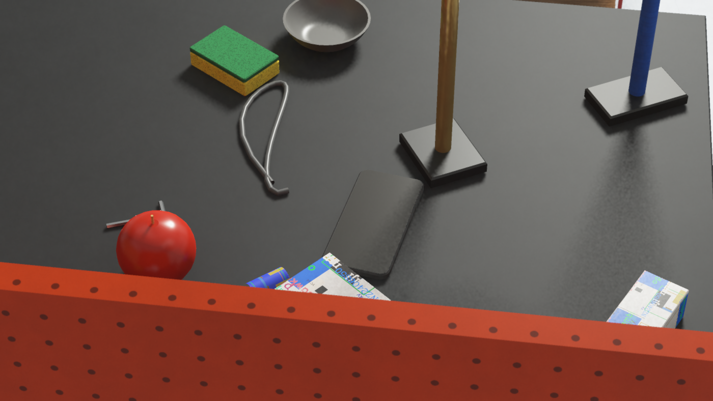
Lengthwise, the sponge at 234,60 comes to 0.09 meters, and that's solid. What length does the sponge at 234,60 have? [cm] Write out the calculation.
Actual size = 9.0 cm, as given
No estimate is needed, so the answer is 9.0 cm.
